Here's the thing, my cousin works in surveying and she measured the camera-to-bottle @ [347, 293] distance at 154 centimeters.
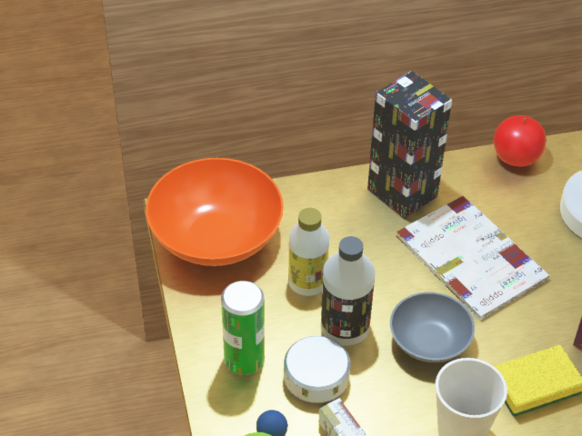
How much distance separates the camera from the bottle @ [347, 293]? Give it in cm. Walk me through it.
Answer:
Distance ≈ 154.0 cm (from the question)
Answer: 154.0 cm
